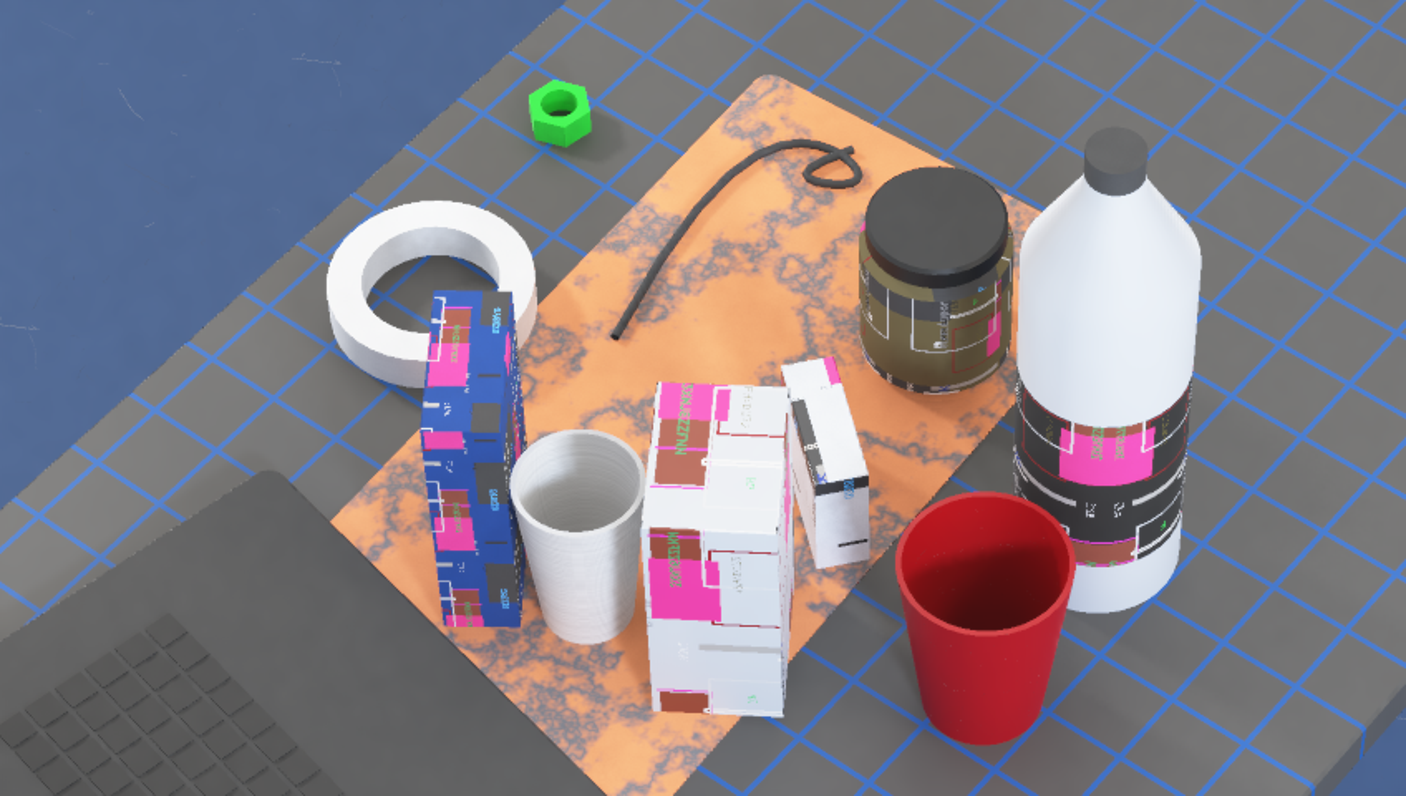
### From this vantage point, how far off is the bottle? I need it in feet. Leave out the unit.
7.7

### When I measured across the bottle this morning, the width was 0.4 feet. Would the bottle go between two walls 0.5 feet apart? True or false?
True.

